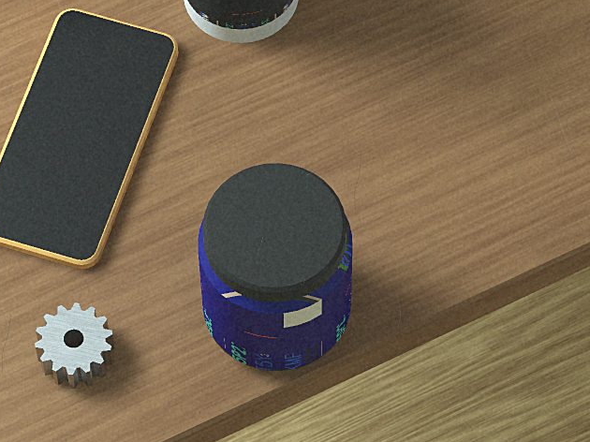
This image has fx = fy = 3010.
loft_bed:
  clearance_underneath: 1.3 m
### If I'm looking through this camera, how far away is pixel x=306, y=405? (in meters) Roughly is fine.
2.3

